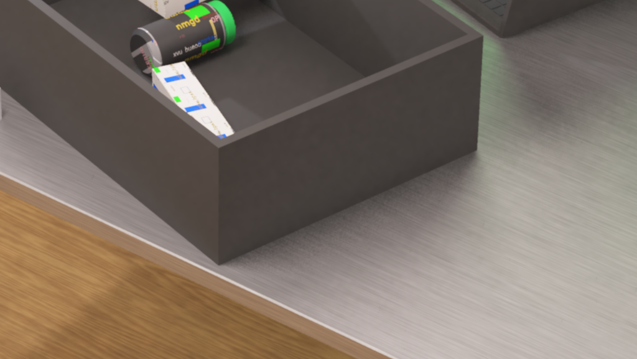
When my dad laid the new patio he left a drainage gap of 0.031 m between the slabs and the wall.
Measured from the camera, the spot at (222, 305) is 5.12 m away.
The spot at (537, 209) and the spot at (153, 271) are 1.22 m apart.
